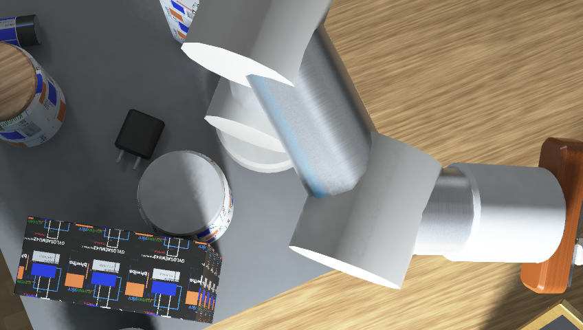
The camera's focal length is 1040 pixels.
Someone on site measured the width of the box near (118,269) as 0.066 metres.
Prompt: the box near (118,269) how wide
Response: 0.066 metres

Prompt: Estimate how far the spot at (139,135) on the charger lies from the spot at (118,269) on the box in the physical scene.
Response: approximately 0.237 metres

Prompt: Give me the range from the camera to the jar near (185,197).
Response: approximately 0.972 metres

